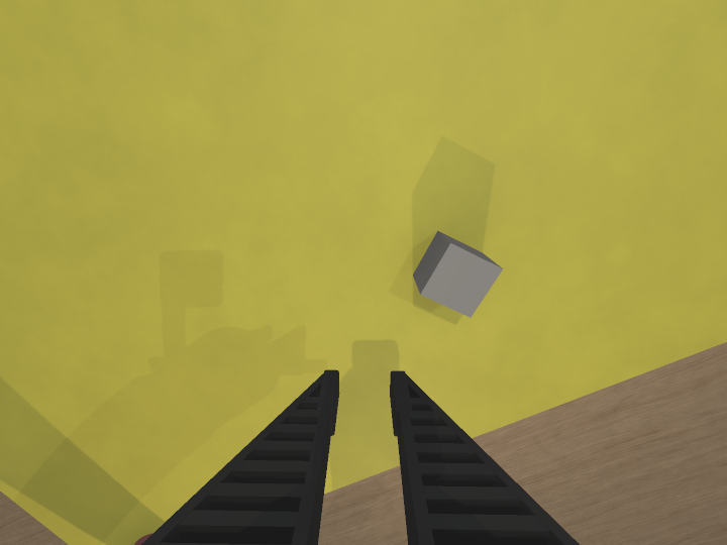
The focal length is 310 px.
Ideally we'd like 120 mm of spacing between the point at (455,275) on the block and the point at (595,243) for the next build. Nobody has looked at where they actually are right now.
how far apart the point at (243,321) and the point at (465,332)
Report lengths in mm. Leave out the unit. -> 172
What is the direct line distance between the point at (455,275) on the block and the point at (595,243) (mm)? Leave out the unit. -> 111
